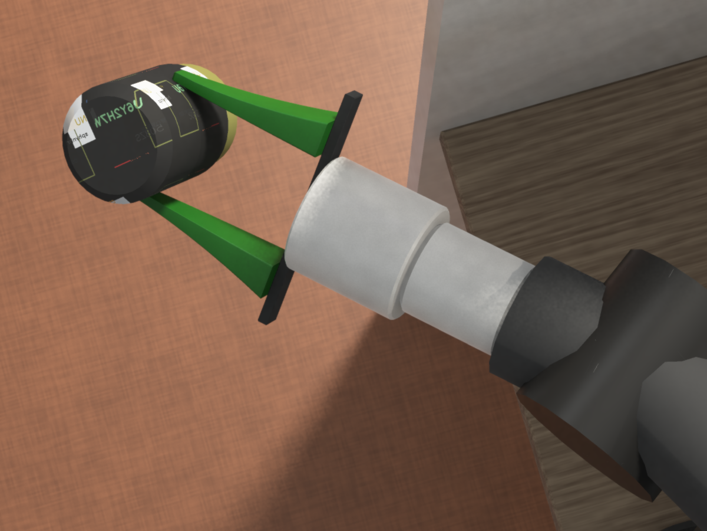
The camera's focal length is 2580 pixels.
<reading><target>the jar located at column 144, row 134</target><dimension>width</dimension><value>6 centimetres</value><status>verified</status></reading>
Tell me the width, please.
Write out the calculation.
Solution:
Actual size ~ 6.0 cm (as stated)
Answer: 6.0 cm
